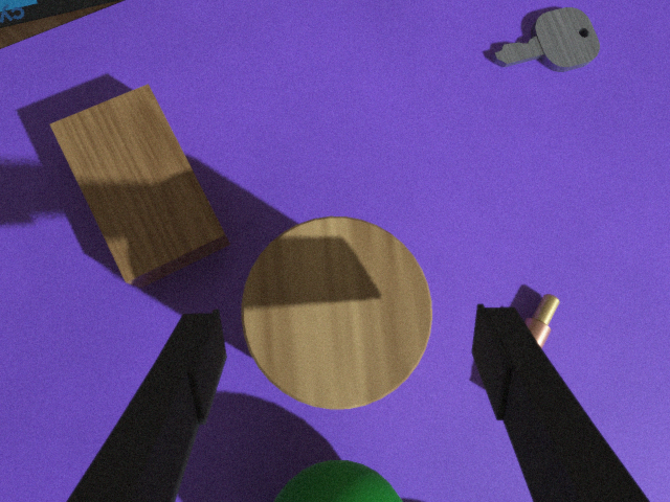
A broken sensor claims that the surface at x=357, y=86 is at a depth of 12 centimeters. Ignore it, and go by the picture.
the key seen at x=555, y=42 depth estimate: 18.4 centimeters
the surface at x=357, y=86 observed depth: 17.6 centimeters
